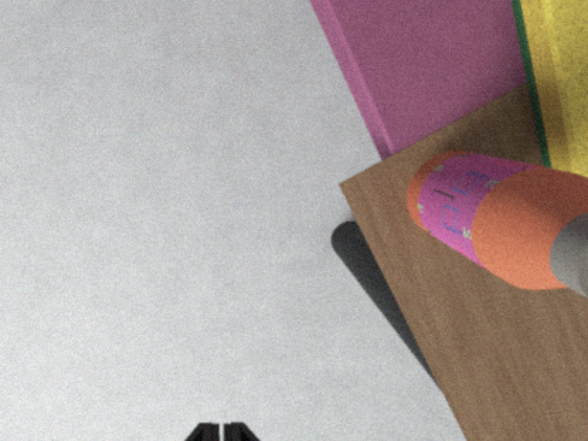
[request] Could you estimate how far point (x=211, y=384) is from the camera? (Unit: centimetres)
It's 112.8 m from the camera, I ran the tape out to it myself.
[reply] About 112.8 cm, going by the photo. Is 112.8 m a typo?
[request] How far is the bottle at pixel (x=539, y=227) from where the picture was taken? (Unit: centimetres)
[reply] 17.8 cm.
